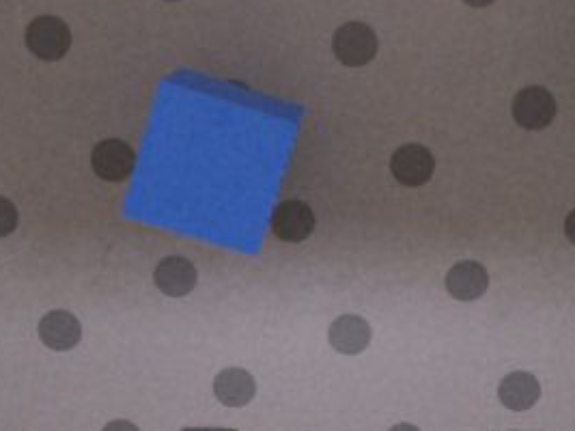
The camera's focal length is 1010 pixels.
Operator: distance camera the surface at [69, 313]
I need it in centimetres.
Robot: 19.4
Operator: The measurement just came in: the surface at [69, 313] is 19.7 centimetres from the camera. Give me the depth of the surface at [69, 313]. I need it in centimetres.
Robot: 19.7
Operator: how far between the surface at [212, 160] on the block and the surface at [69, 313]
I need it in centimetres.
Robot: 5.1
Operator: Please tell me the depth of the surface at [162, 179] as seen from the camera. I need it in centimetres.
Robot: 16.6
